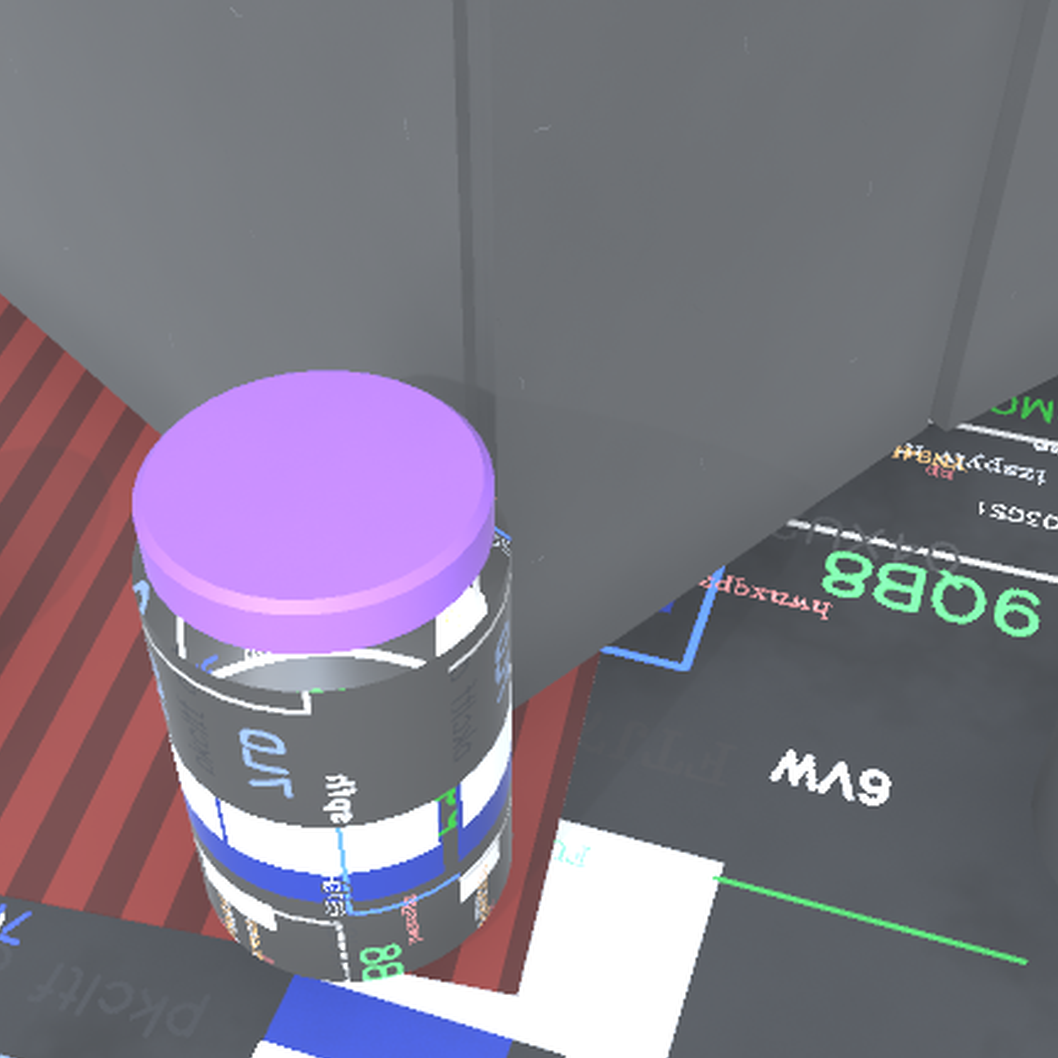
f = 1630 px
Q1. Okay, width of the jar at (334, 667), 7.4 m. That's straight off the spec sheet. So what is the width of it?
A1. 7.4 m can't be right. It looks like about 7.4 centimetres.

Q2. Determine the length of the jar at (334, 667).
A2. 14.3 centimetres

